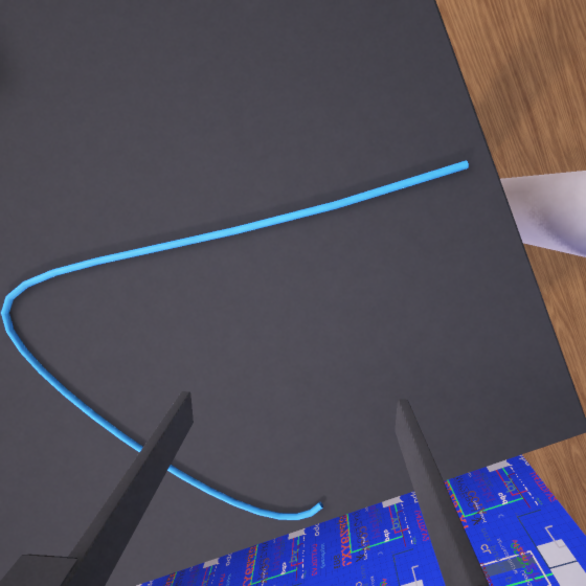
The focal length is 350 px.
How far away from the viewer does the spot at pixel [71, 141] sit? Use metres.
0.242 m.

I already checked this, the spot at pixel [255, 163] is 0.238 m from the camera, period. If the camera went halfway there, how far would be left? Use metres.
0.119 m.

